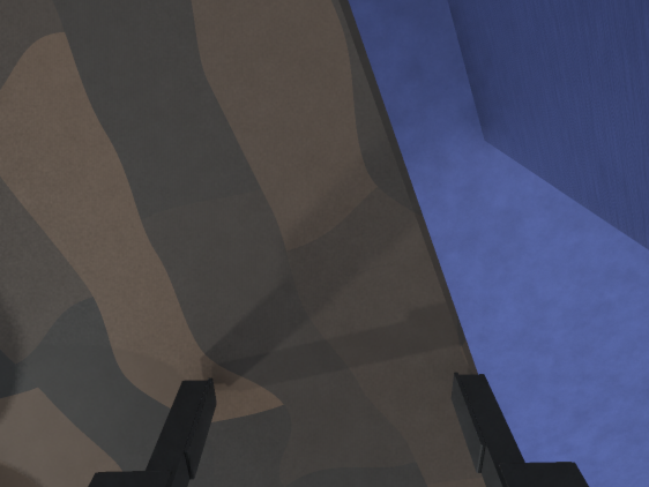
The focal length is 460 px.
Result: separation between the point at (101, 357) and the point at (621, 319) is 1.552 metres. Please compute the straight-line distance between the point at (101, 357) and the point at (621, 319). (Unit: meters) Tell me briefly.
1.552 m
